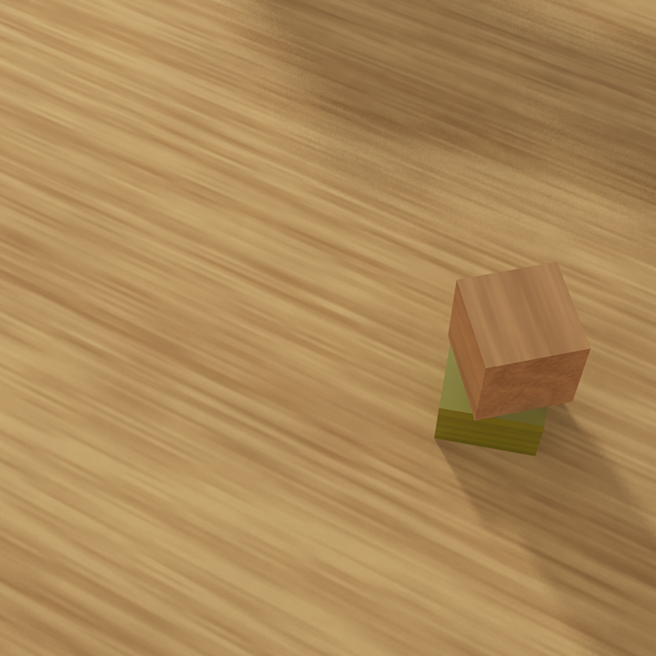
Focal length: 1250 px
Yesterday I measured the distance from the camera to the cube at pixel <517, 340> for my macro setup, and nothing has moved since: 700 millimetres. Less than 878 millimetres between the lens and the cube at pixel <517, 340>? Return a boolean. True
